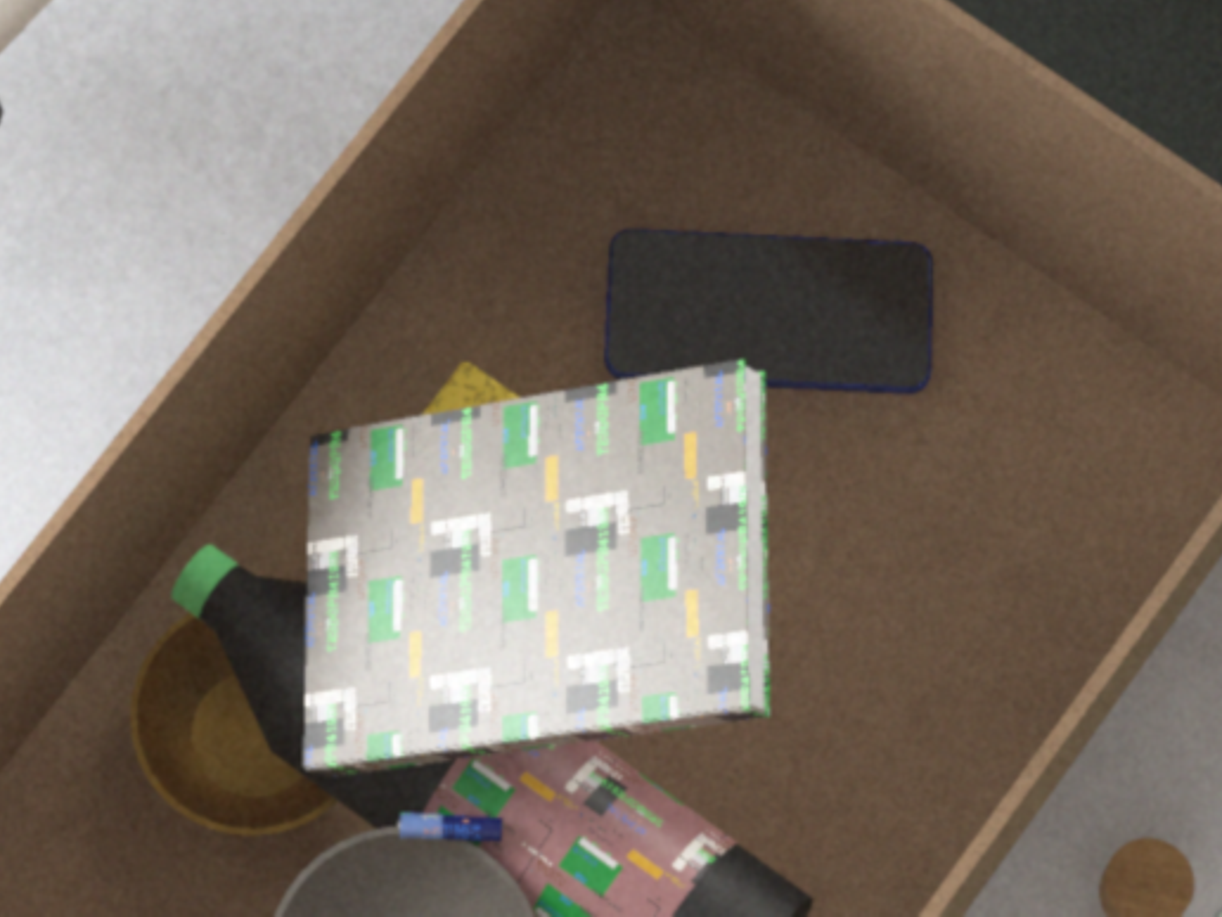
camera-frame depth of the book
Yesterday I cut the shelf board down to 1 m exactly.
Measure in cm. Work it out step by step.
Real span: about 15.4 cm
Edge pixels: (512, 400), (558, 745)
Apparent span = sqrt((558 - 512)^2 + (745 - 400)^2) = 348 px
Focal length: about 5130 px
Distance from the camera = focal length * real span / apparent span = 5130 * 15.4 / 348 = 227.0 cm
